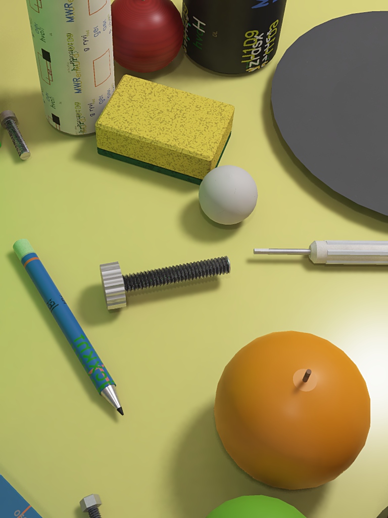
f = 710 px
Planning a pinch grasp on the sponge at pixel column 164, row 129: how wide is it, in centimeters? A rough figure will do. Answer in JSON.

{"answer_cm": 6}

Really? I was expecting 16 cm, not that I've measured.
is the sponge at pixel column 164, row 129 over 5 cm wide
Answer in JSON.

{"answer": true}

